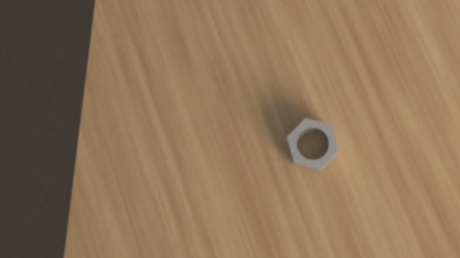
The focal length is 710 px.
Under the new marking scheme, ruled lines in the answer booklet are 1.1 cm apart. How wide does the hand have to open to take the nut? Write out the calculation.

Depth ≈ 19.5 cm
Edges: (293, 164), (331, 125)
Span in the image = √((331 − 293)² + (164 − 125)²) = 54 px
Real span = depth × span in the image ÷ focal length = 19.5 × 54 ÷ 710 = 1.5 cm
